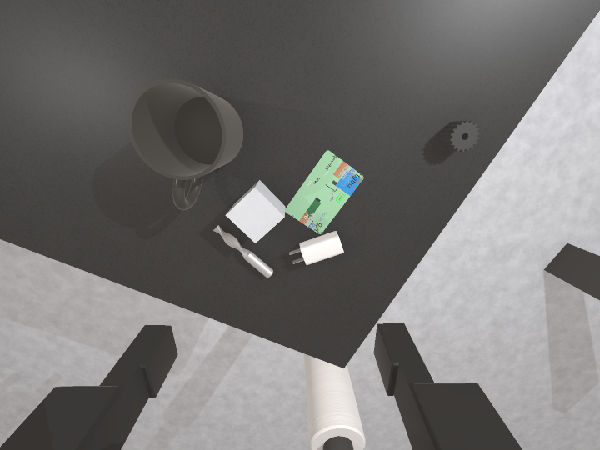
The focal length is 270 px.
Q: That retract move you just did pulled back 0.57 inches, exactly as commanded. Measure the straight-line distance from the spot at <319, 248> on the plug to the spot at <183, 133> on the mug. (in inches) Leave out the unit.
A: 7.6
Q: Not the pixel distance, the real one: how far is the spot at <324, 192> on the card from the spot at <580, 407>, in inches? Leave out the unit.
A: 98.5
